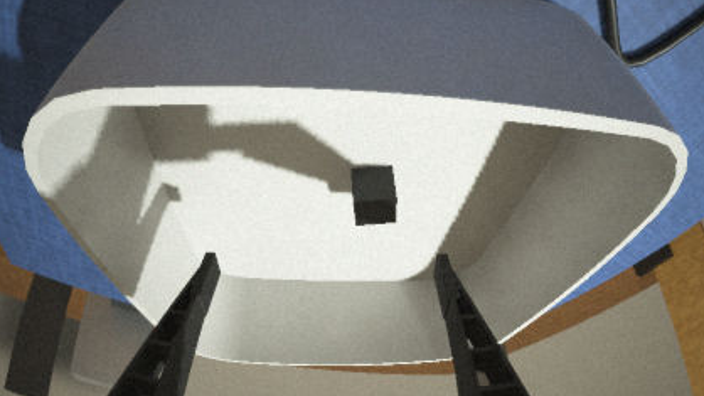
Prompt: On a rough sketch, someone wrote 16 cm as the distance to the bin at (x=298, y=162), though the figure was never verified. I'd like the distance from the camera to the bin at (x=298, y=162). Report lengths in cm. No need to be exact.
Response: 17

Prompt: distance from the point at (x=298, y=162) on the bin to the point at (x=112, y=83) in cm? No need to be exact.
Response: 11

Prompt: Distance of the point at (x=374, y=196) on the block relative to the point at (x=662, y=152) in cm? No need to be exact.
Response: 11

